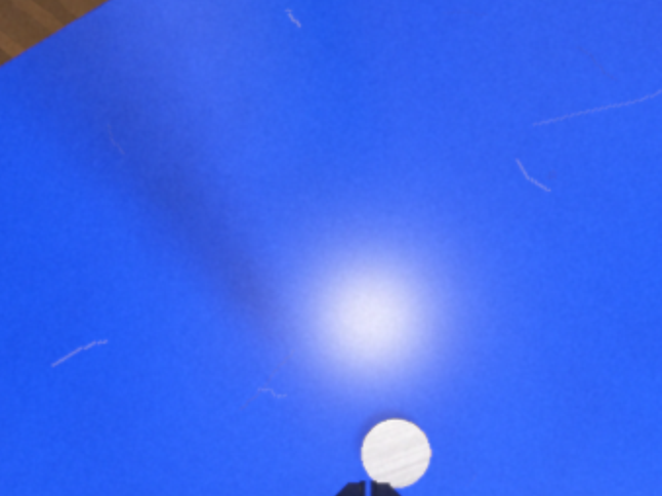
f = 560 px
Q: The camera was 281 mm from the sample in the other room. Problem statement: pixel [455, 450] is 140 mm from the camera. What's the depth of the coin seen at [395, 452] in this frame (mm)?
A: 139mm.
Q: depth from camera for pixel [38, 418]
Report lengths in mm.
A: 148mm.
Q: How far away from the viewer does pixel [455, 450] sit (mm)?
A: 140mm.
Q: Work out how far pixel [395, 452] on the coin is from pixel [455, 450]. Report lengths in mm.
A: 16mm.
